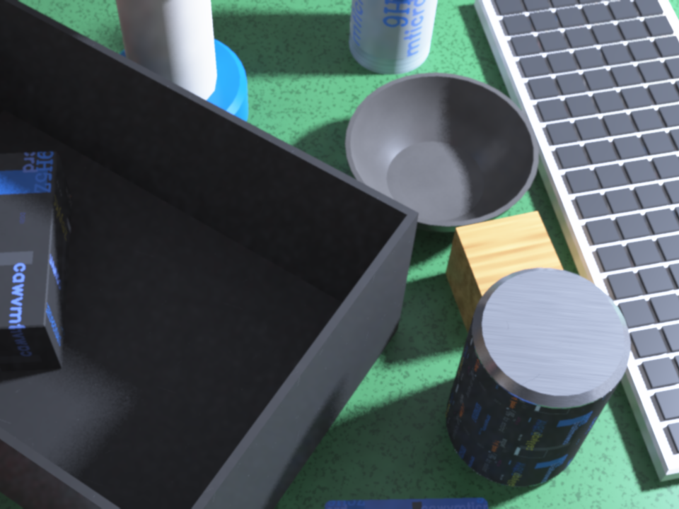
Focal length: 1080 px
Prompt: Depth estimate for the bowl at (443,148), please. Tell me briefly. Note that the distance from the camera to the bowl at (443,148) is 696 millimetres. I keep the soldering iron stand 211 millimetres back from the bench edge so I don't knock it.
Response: Using the given value, 696 millimetres.

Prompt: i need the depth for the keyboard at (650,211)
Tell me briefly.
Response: That's 660 millimetres.

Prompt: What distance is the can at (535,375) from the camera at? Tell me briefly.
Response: 495 millimetres.

